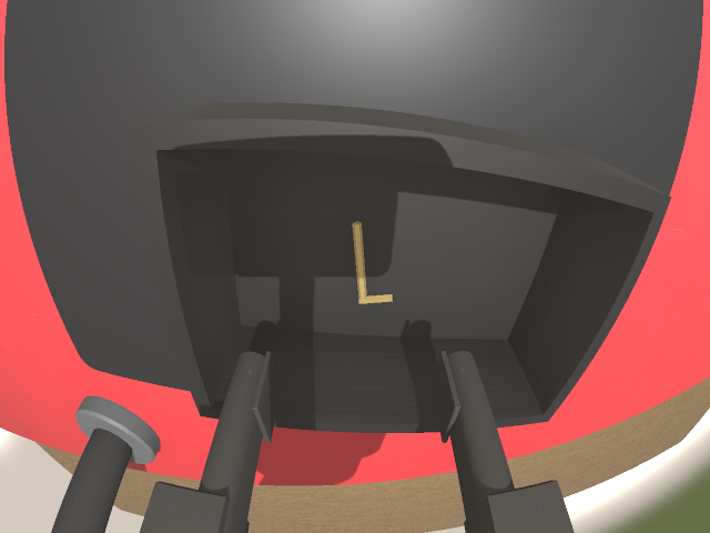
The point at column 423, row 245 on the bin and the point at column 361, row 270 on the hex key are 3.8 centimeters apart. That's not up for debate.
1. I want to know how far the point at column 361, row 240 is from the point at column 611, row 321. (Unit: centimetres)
Roughly 14 centimeters.
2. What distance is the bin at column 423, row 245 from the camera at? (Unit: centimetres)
Roughly 18.9 centimeters.
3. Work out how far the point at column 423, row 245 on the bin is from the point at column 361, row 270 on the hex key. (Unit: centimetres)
3.8 centimeters.
